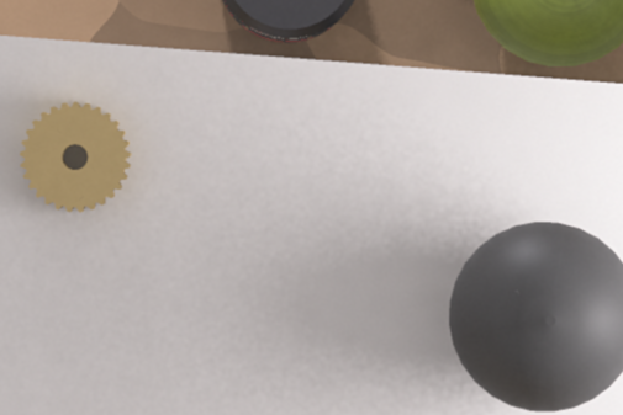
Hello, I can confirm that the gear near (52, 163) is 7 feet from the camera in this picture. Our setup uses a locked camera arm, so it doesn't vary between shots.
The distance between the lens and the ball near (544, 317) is 7 feet.
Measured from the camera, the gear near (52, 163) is 7 feet away.
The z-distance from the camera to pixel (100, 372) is 7 feet.
